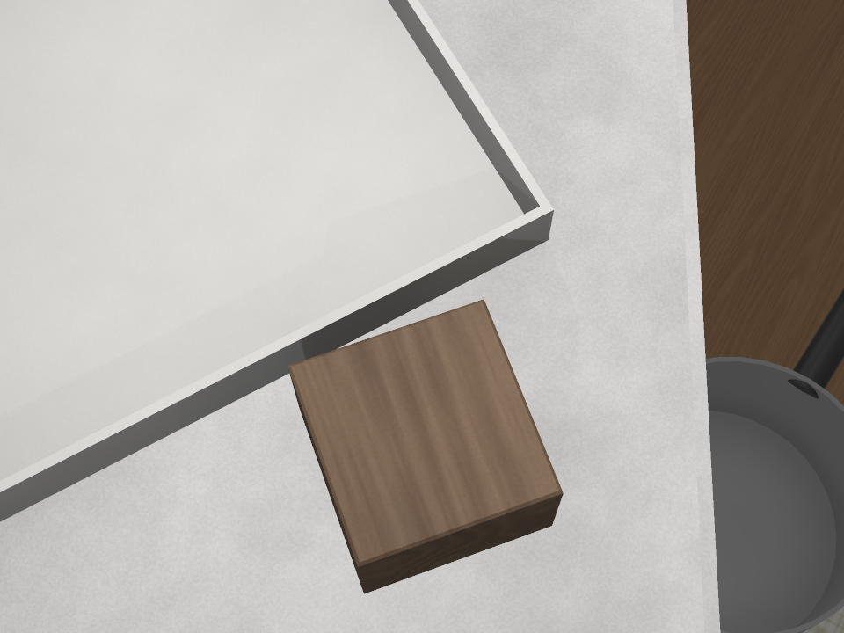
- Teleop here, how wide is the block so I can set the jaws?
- 53 millimetres.
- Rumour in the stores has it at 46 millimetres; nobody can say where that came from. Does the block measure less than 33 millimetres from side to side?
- Nope.
